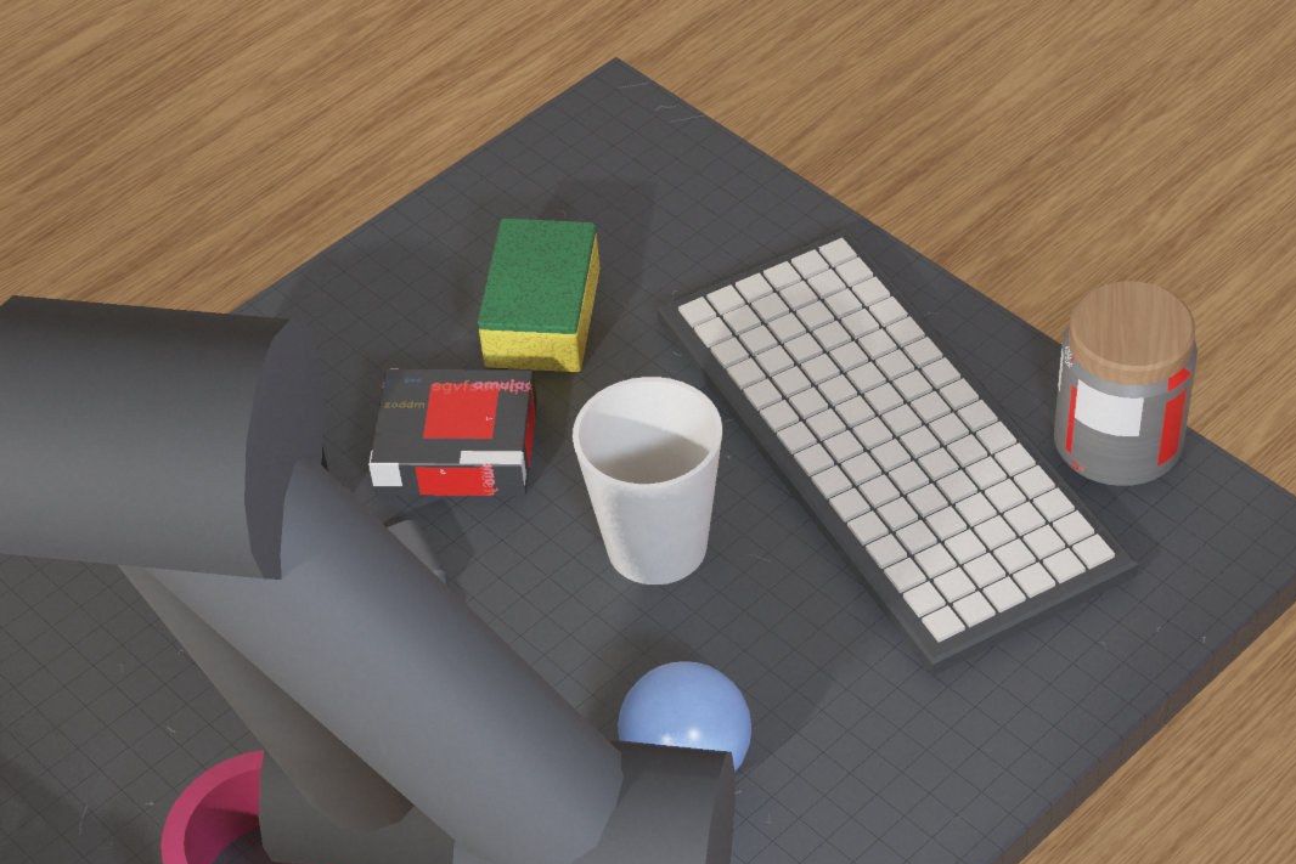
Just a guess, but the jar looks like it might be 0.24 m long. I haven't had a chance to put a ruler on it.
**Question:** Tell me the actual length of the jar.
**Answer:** Roughly 0.11 m

